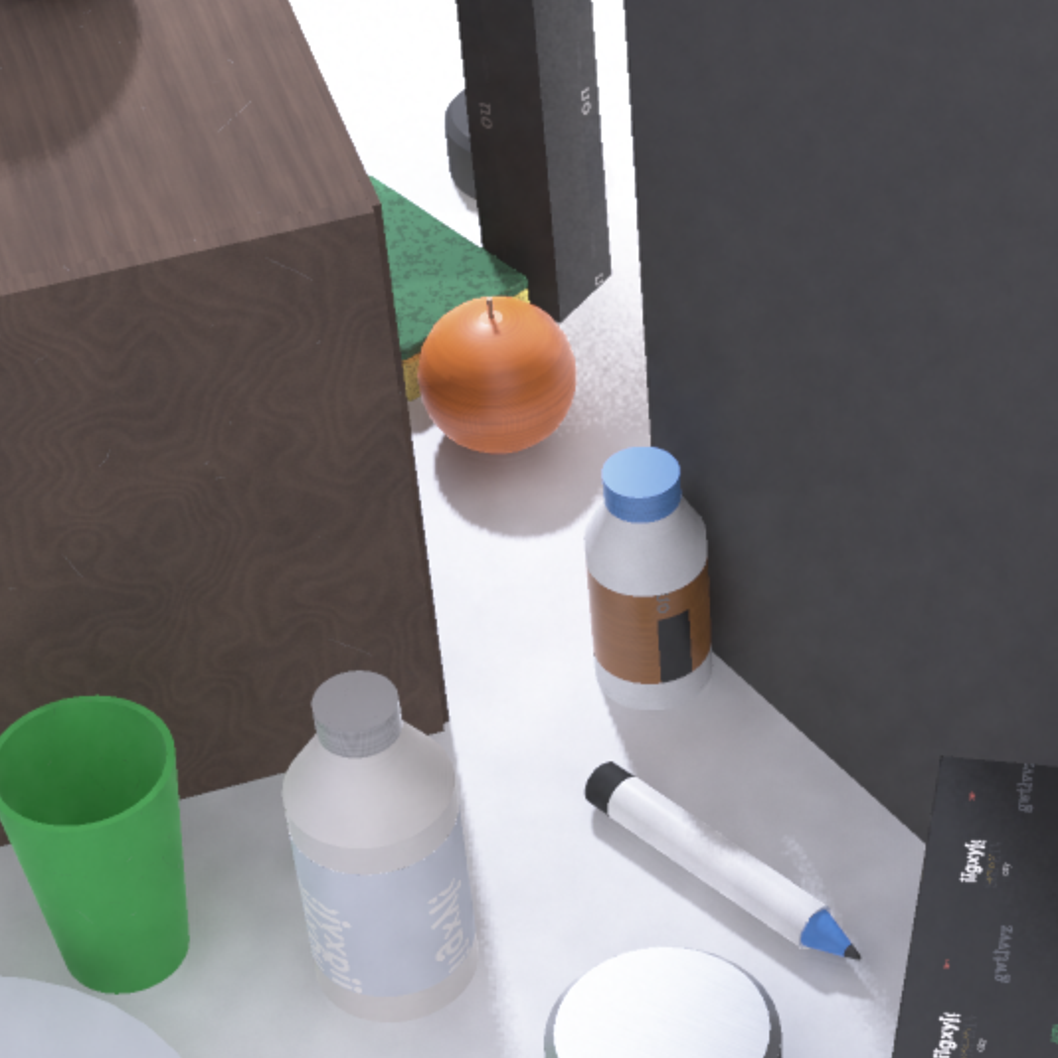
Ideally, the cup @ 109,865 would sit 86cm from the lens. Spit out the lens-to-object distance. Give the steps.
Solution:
True size ~ 5.9 cm
Edges: (28, 877), (179, 809)
Size in the image = sqrt((179 - 28)**2 + (877 - 809)**2) = 166 px
Focal length ~ 3270 px
Distance = focal length * true size / size in the image = 3270 * 5.9 / 166 = 116.2 cm
